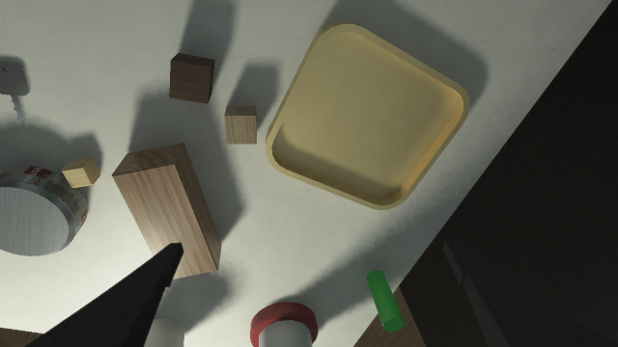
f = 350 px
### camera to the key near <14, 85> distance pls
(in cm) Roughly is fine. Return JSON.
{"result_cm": 29}

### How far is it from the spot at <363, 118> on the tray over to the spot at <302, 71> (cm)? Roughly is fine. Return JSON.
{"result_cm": 8}

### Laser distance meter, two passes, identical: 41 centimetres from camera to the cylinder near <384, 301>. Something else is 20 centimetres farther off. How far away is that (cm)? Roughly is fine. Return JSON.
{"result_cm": 61}

